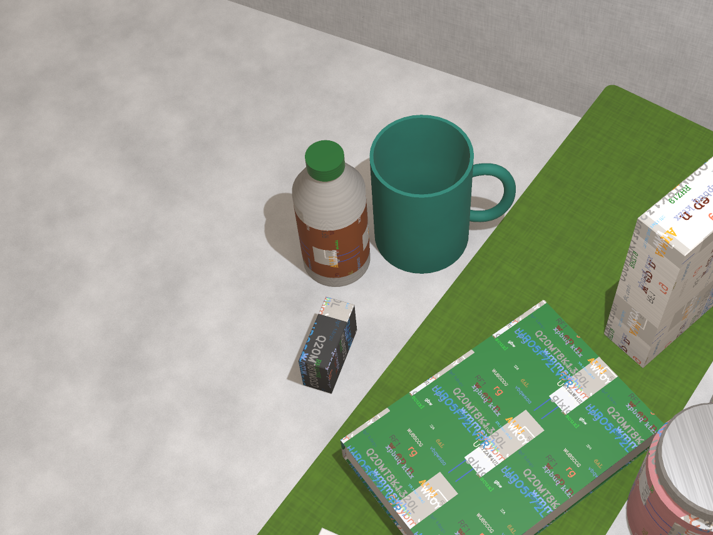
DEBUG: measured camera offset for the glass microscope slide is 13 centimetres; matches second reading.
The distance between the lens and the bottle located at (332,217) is 86.1 centimetres.
